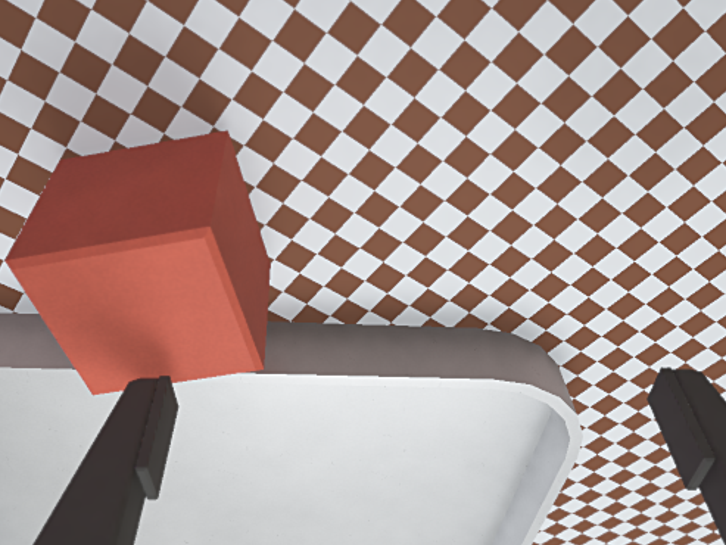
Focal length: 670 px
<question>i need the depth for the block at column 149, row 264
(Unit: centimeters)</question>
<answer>12.7 cm</answer>
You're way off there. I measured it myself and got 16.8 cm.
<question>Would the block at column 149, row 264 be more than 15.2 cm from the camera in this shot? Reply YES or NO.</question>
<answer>YES</answer>
